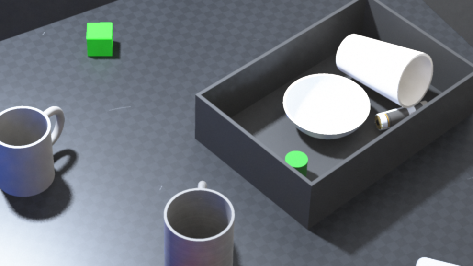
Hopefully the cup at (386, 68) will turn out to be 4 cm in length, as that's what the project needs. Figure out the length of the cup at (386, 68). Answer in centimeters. Around 12 cm.
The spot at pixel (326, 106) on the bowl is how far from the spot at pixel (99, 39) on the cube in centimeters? Around 31 cm.
